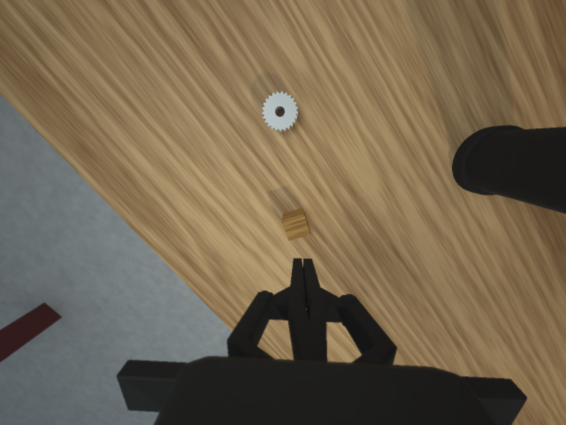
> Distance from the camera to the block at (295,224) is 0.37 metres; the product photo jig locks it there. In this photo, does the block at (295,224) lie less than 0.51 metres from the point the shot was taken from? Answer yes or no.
Yes
